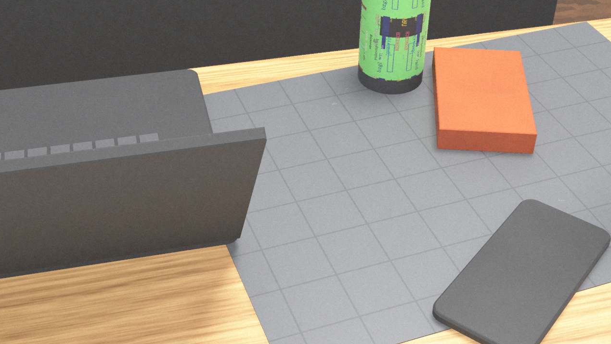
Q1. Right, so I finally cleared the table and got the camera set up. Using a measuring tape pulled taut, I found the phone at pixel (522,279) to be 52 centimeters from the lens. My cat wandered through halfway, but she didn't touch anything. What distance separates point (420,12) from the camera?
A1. 63.8 centimeters

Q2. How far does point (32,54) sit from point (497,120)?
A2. 50 centimeters

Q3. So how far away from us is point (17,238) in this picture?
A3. 45.8 centimeters

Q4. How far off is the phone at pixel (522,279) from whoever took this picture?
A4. 52 centimeters

